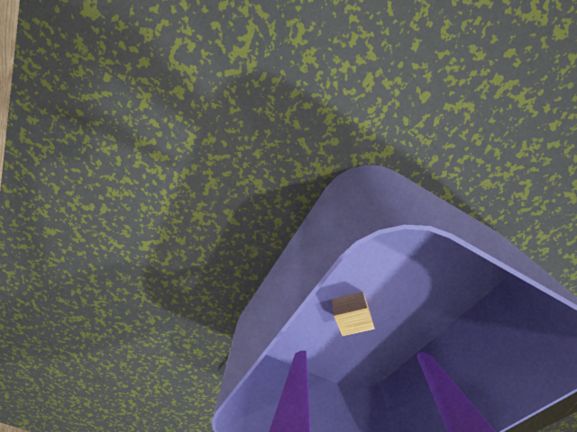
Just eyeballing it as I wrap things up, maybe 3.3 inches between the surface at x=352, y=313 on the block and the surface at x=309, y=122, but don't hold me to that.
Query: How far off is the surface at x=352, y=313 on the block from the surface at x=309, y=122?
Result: They're about 5.8 inches apart.
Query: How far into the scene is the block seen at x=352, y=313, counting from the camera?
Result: 8.7 inches from the camera.
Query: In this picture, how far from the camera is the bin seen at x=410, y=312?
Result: It's roughly 9.6 inches from the lens.
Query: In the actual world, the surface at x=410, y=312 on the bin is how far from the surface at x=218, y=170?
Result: approx 7.8 inches
